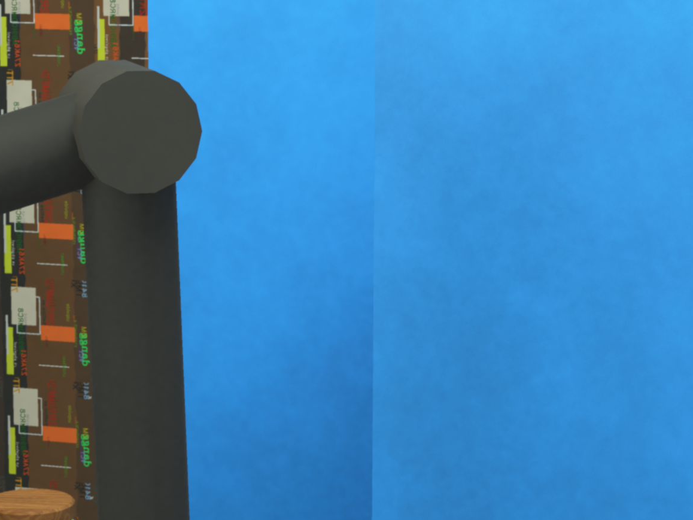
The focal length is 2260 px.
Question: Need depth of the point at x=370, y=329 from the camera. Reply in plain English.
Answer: Its depth is about 67.8 inches.

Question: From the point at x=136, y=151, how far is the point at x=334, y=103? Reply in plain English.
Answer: Around 23.9 inches.

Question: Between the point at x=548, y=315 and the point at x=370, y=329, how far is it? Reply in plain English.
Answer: Around 17.8 inches.

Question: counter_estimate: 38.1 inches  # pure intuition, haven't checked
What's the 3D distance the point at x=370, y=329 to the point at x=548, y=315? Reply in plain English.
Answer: Estimated: 17.8 inches.

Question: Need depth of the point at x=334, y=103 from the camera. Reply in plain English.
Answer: About 66.9 inches.

